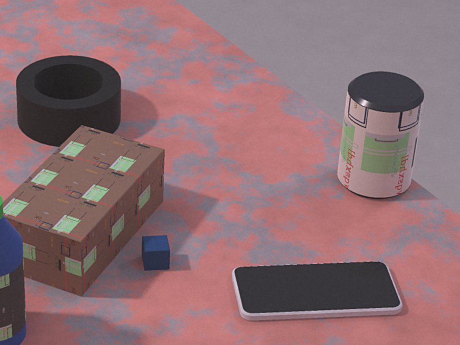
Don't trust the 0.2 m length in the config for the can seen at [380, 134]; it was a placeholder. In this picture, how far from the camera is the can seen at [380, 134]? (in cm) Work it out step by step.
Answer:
Actual span ≈ 12.6 cm
Opposite edges: (372, 198), (388, 72)
Span in the image = √((388 − 372)² + (198 − 72)²) = 127 px
Focal length ≈ 1350 px
Distance from the camera = focal length × actual span ÷ span in the image = 1350 × 12.6 ÷ 127 = 133.9 cm
